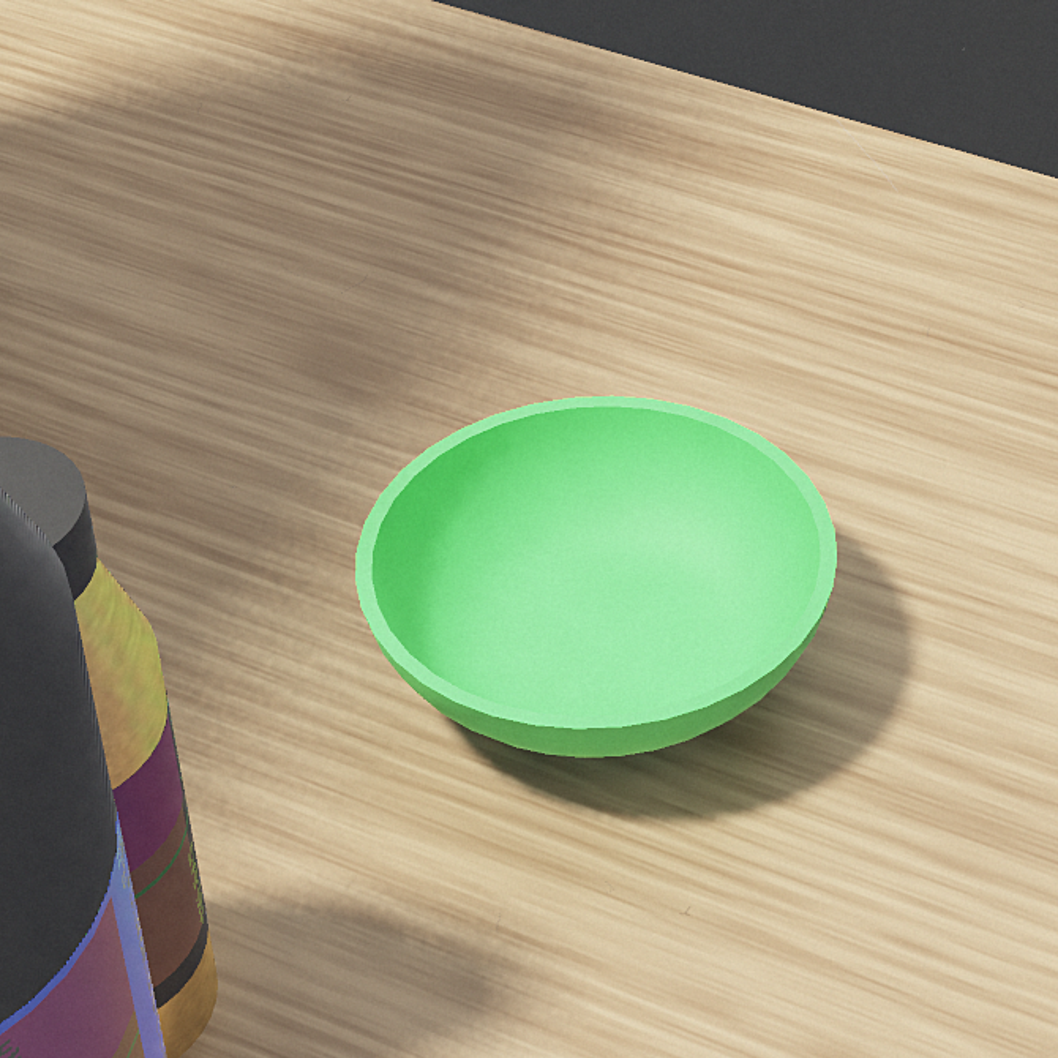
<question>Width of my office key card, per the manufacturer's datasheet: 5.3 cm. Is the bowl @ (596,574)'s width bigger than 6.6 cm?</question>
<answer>Yes.</answer>
